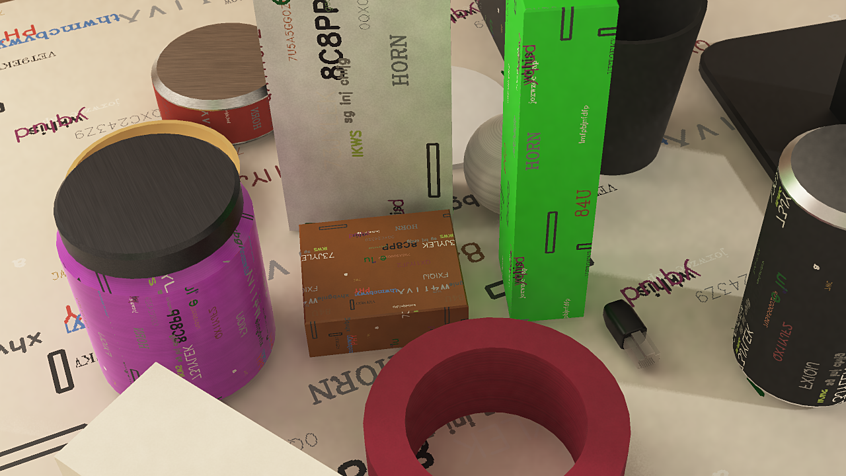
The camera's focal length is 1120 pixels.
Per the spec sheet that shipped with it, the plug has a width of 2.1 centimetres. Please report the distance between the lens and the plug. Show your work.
Physical span = 2.1 cm, as given
Opposite edges: (617, 343), (644, 325)
Span in the image = sqrt((644 - 617)^2 + (343 - 325)^2) = 32 px
Depth = focal length * physical span / span in the image = 1120 * 2.1 / 32 = 73.5 cm
